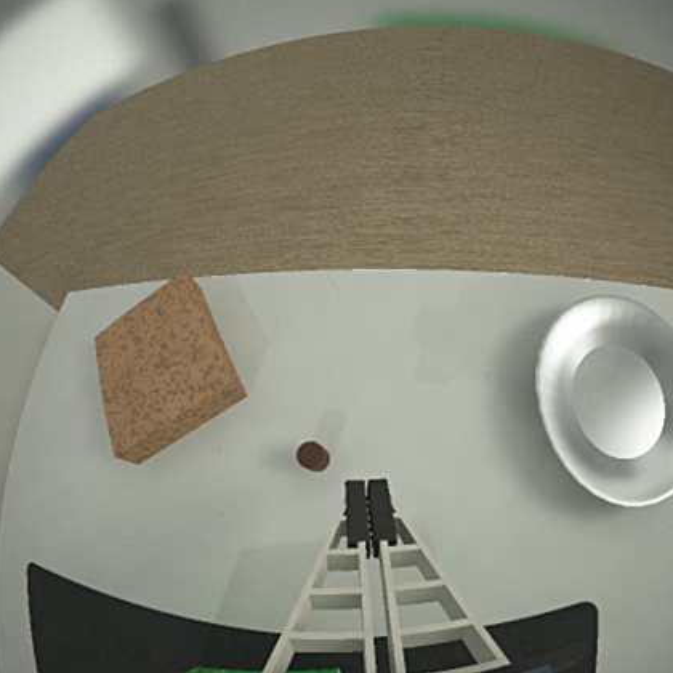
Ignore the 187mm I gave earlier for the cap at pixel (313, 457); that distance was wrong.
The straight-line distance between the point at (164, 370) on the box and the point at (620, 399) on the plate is 333mm.
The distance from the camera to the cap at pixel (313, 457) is 203mm.
